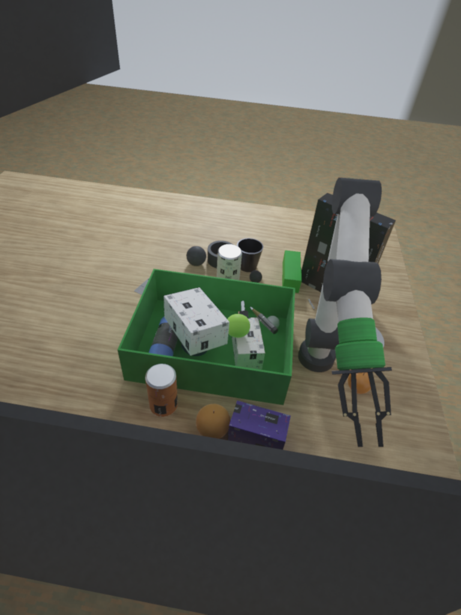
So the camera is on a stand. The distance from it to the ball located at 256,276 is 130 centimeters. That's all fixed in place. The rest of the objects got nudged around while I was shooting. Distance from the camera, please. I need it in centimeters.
The stated value is 130 centimeters.

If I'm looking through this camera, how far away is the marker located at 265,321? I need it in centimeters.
That's 108 centimeters.

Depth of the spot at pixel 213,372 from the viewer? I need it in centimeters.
The depth is 95 centimeters.

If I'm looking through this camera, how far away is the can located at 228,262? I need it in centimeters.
Depth: 124 centimeters.

